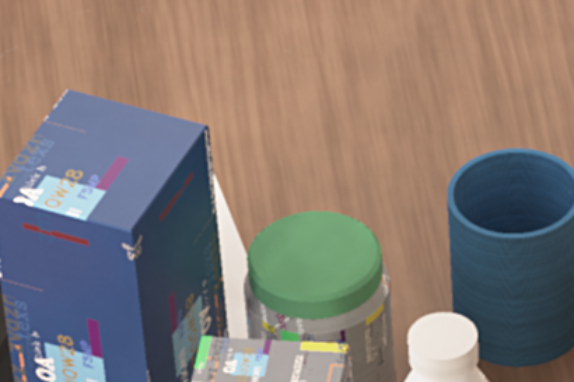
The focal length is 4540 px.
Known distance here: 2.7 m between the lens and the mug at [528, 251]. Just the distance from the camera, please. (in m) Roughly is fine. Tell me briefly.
Based on your figure, 2.7 m.

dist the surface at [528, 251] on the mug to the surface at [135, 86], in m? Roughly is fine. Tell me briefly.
0.4 m

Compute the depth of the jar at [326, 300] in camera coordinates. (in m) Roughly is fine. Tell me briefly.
Depth: 2.6 m.

